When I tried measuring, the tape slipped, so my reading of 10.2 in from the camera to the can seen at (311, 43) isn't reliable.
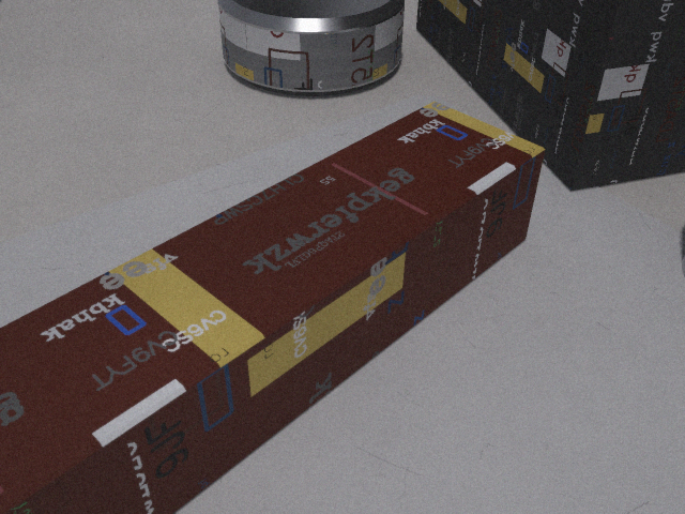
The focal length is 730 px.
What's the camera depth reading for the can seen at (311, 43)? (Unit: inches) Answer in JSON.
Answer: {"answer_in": 11.9}
